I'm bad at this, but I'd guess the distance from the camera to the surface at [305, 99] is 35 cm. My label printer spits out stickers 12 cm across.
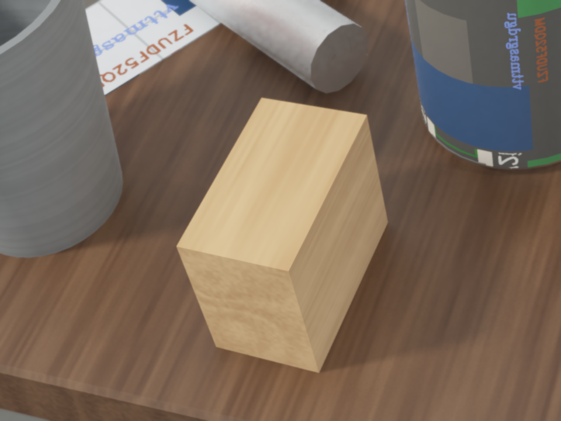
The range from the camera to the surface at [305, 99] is 45 cm.
